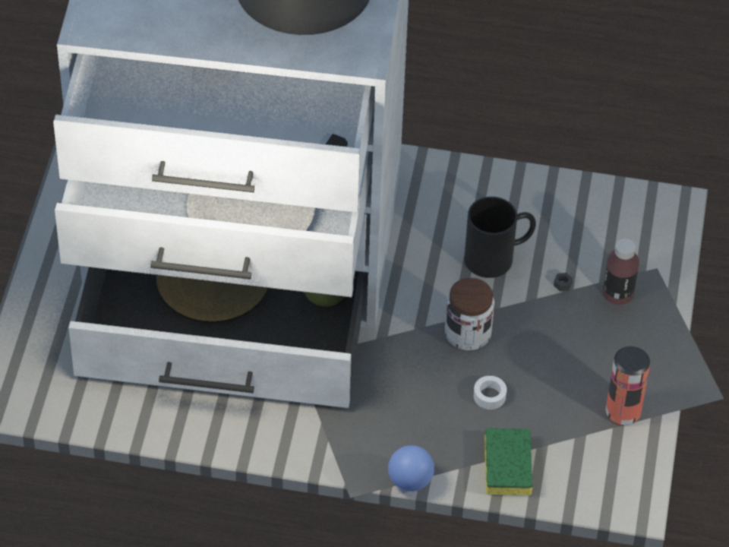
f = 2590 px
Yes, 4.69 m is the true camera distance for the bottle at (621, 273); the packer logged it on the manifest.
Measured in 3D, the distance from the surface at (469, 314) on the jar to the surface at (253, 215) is 0.45 m.
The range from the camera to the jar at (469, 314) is 4.6 m.
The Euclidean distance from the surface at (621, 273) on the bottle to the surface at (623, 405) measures 0.27 m.
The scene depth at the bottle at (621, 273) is 4.69 m.
